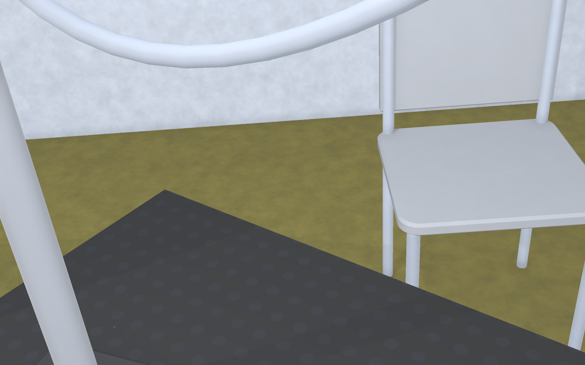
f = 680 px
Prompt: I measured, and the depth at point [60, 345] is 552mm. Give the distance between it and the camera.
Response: 552mm

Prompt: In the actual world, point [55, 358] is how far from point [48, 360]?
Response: 105mm

